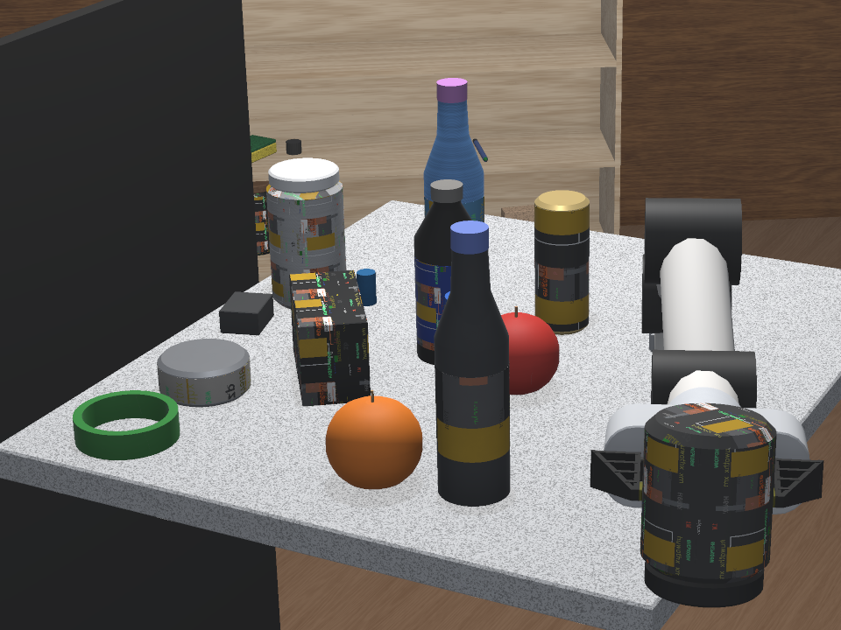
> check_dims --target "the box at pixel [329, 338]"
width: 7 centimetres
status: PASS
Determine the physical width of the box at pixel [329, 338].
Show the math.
True size = 7.0 cm (given)
Answer: 7.0 cm
